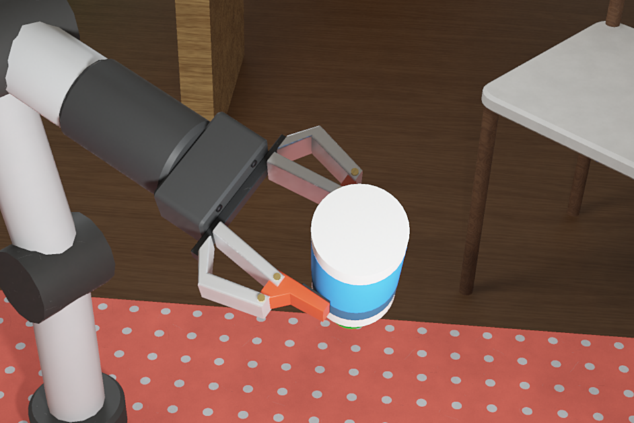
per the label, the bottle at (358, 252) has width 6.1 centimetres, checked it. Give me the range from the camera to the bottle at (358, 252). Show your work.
Actual size = 6.1 cm, as given
Endpoints: (311, 256), (403, 256)
Size in the image = 403 − 311 = 92 px
Focal length ≈ 1060 px
Depth = focal length × actual size ÷ size in the image = 1060 × 6.1 ÷ 92 = 70.3 cm
